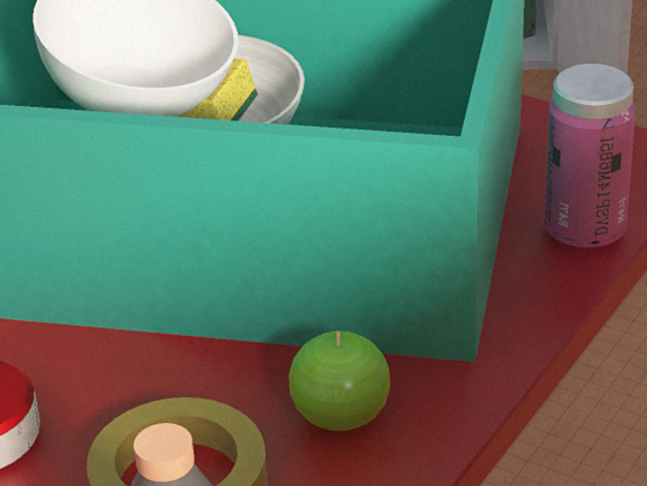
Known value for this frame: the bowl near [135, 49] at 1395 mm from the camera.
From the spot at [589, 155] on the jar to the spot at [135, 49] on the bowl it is 366 mm.
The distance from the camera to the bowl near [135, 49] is 1395 mm.
